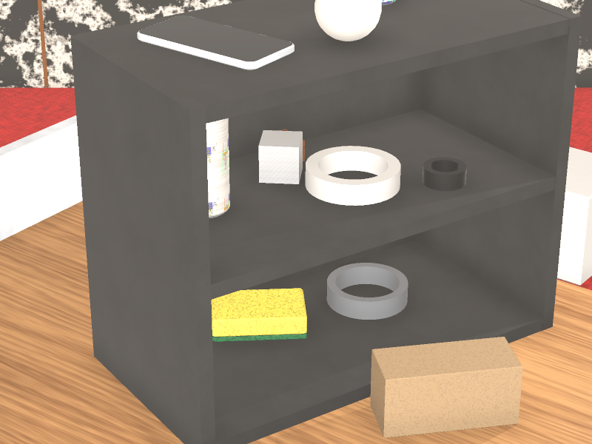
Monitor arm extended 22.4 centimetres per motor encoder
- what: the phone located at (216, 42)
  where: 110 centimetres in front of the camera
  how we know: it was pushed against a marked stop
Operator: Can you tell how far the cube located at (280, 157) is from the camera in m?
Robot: 1.21
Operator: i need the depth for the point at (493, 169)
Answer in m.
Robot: 1.25
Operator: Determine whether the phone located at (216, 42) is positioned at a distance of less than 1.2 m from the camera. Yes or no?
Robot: Yes
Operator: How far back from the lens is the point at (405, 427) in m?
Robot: 1.15
